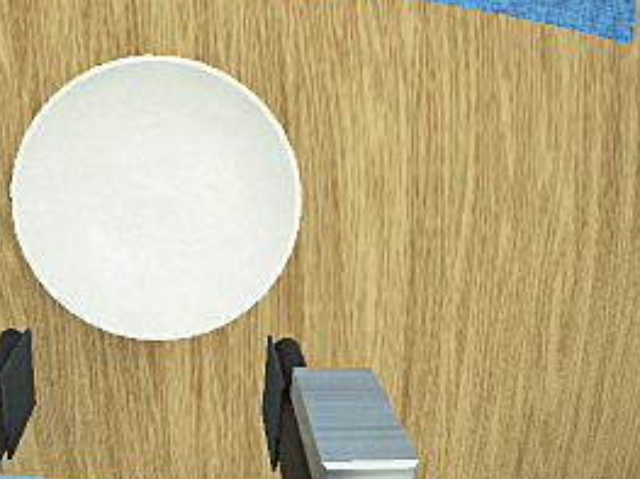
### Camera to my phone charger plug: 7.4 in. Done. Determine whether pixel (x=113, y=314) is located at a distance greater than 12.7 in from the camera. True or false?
true

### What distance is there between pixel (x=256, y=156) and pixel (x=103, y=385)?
about 7.4 in

